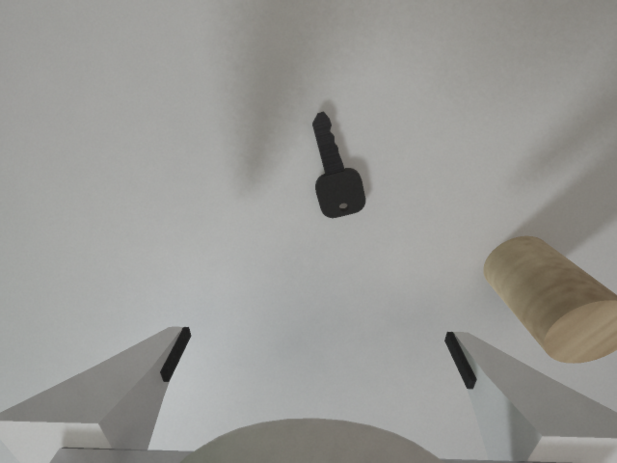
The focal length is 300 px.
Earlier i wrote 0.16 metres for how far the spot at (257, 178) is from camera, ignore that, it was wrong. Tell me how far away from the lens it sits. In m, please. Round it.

Approx. 0.13 metres

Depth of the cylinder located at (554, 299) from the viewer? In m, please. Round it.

Approx. 0.11 metres

